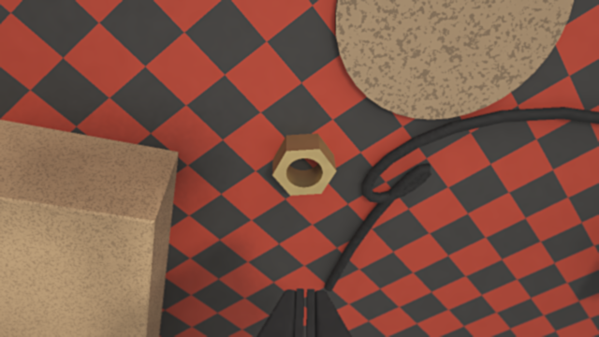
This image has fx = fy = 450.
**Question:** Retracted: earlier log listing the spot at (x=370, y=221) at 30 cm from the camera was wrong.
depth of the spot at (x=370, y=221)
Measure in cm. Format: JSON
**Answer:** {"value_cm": 23.7}

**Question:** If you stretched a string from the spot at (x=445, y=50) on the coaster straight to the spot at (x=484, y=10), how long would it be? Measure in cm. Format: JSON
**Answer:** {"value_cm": 2}

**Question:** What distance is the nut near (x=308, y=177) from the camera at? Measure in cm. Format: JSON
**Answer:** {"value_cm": 21.8}

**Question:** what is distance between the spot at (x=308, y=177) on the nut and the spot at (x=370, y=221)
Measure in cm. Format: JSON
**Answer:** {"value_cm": 4.5}

